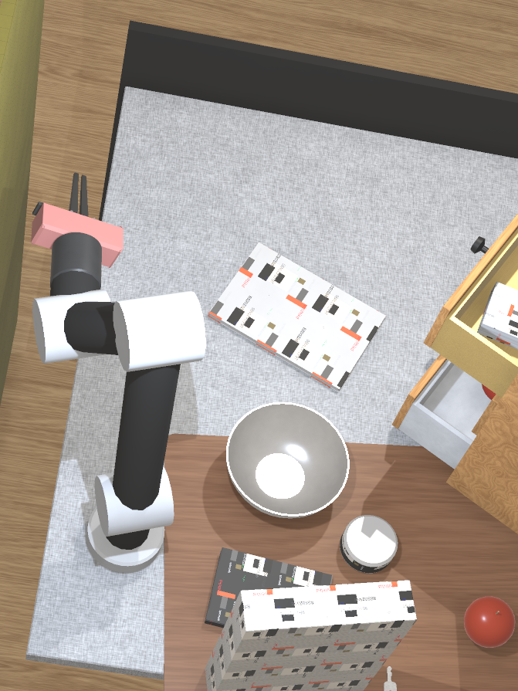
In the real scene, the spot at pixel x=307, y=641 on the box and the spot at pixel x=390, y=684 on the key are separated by 0.3 meters, point to point.
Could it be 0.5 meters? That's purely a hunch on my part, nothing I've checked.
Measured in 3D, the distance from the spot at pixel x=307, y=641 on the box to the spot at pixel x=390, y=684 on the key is 0.3 meters.
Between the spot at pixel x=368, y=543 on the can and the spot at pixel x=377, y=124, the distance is 0.8 meters.
